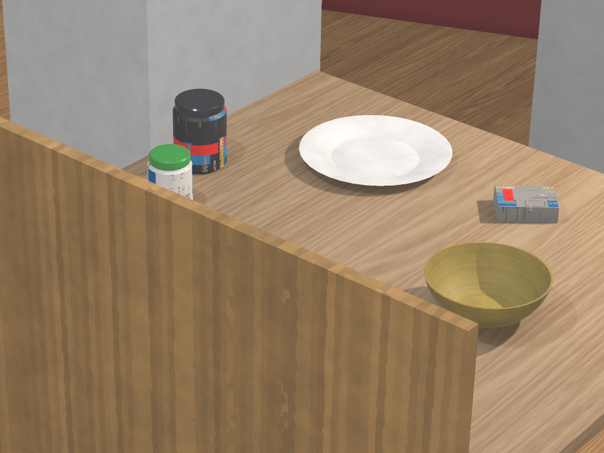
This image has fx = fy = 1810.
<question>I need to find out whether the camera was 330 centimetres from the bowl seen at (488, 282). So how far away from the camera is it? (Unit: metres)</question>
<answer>2.64 metres.</answer>
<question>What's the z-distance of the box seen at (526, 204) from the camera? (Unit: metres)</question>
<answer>2.82 metres.</answer>
